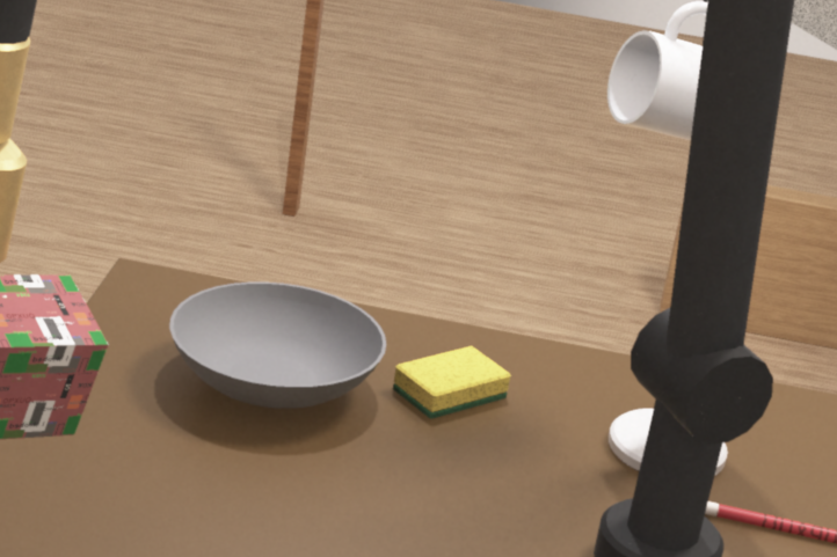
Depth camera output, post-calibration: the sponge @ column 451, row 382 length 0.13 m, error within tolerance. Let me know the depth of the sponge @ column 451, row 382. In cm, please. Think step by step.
Real size = 13.0 cm (as stated)
Edges: (400, 395), (503, 369)
Apparent size = √((503 − 400)² + (395 − 369)²) = 106 px
Focal length ≈ 1770 px
Distance from the camera = focal length × real size ÷ apparent size = 1770 × 13.0 ÷ 106 = 217.1 cm
